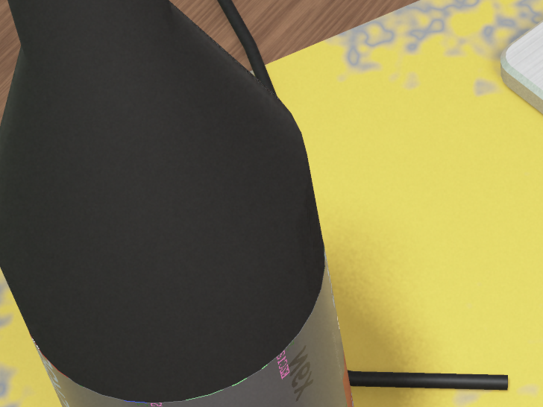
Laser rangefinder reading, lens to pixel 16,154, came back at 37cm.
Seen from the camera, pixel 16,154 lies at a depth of 37cm.
